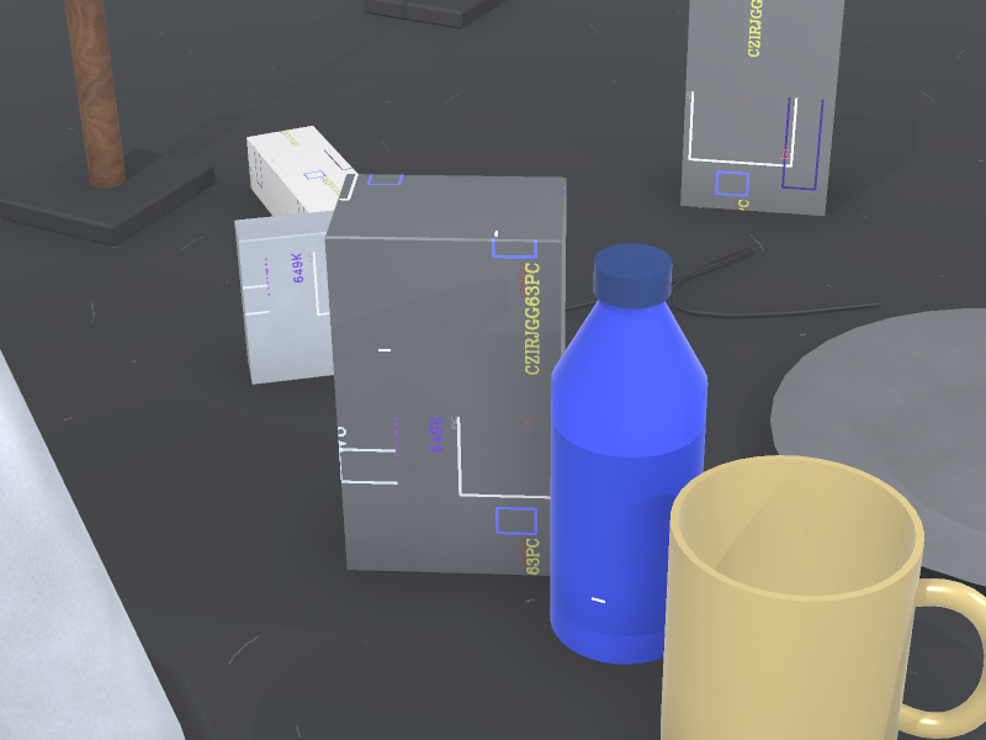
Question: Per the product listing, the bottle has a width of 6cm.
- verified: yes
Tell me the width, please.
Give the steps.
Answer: Physical size = 6.0 cm (given)
No estimate is needed, so the answer is 6.0 cm.
